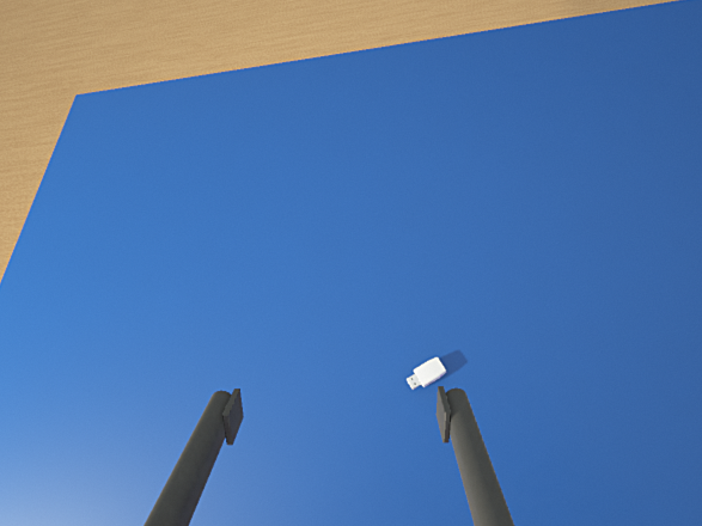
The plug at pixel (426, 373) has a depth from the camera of 11 in.
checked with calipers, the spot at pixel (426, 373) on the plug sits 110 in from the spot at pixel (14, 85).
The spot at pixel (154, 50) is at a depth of 83 in.
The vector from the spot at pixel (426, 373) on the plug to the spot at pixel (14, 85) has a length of 110 in.
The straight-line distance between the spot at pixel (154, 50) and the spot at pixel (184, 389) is 87 in.
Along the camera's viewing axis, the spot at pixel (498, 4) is 66 in out.
